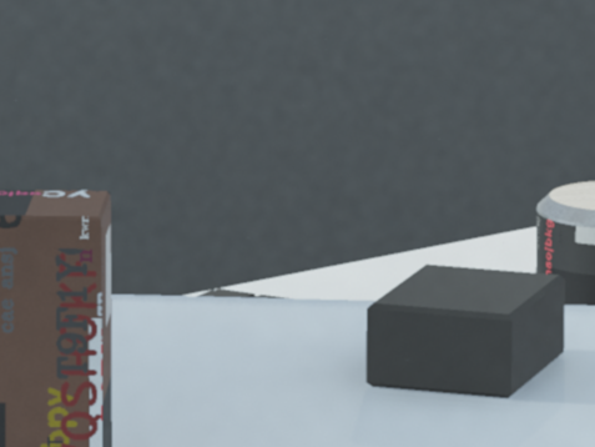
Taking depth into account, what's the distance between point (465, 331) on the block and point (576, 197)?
0.4 m
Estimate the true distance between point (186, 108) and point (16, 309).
4.53 m
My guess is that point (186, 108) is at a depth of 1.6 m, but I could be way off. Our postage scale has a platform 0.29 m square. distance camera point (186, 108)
5.98 m
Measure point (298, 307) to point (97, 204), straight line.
0.2 m
